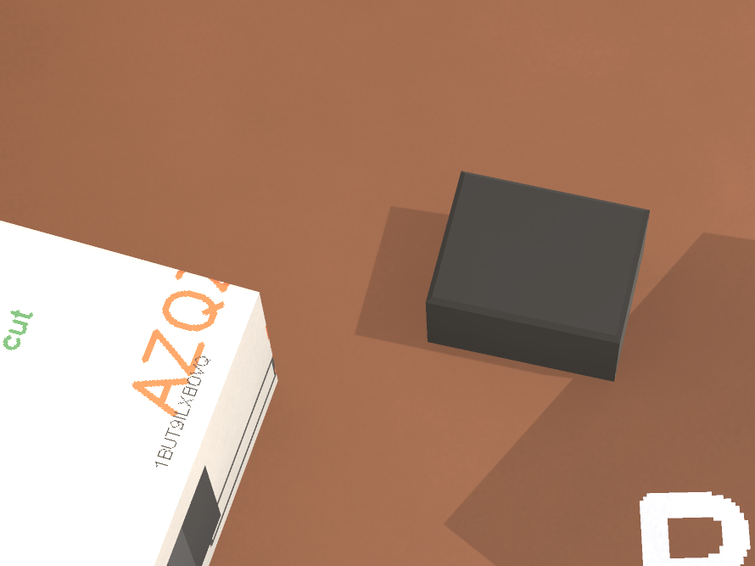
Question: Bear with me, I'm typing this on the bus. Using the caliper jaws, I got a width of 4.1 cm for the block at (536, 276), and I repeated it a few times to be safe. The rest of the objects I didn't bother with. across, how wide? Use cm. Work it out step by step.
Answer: Actual span: about 4.1 cm (from the question)
So the width is 4.1 cm.
